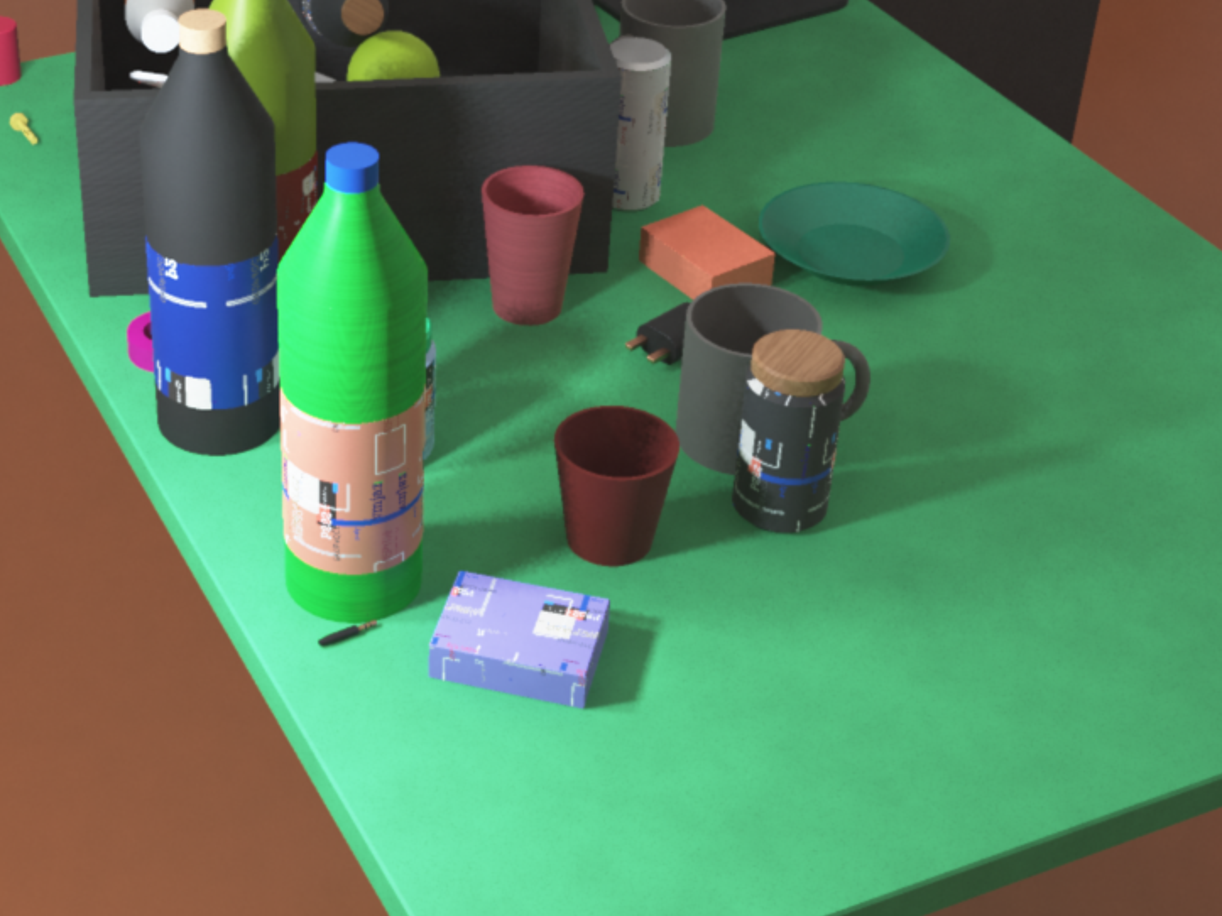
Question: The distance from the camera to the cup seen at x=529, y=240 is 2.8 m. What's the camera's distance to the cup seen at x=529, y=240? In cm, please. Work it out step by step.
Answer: Depth ≈ 280.0 cm (as stated)
No estimate is needed, so the answer is 280.0 cm.
